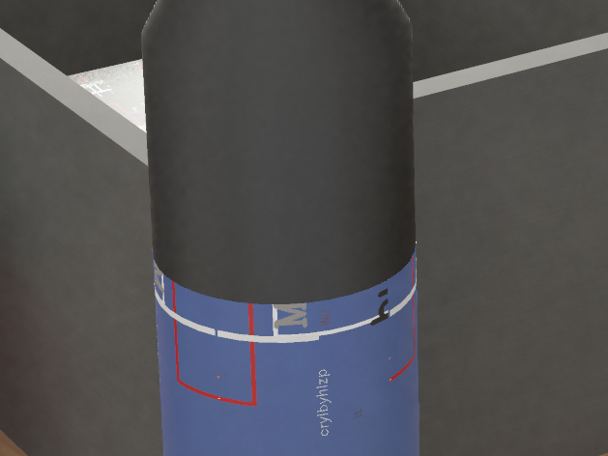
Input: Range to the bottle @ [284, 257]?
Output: The distance between the lens and the bottle @ [284, 257] is 1053 millimeters.
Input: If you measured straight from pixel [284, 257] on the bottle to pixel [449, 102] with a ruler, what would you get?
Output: From pixel [284, 257] on the bottle to pixel [449, 102] it is 151 millimeters.
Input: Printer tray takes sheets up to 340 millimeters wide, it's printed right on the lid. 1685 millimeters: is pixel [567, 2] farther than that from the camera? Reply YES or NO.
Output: NO
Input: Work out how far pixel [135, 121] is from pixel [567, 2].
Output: Taking depth into account, pixel [135, 121] and pixel [567, 2] are 201 millimeters apart.
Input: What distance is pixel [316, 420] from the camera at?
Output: Pixel [316, 420] is at a depth of 1079 millimeters.
